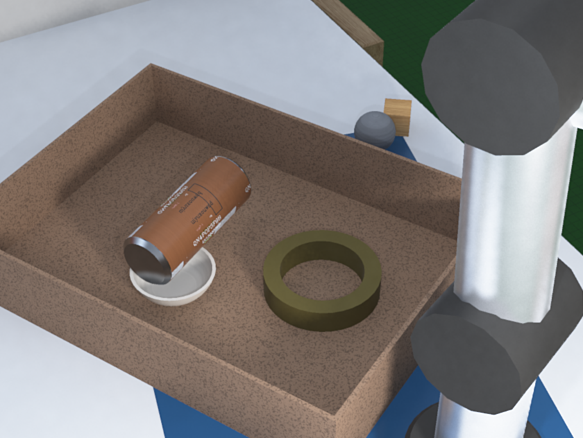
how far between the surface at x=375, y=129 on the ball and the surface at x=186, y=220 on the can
10.1 inches
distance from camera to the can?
39.4 inches
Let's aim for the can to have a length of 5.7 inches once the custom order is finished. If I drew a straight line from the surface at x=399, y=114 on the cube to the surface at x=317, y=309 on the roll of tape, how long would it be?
11.5 inches
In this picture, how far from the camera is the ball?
45.4 inches
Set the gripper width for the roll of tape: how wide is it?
4.1 inches
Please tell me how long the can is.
5.5 inches
